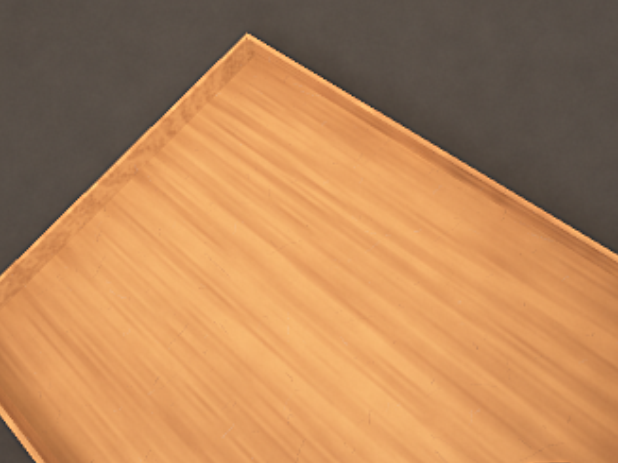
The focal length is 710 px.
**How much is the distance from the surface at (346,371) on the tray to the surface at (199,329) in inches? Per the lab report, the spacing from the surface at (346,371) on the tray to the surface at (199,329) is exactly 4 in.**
4 in

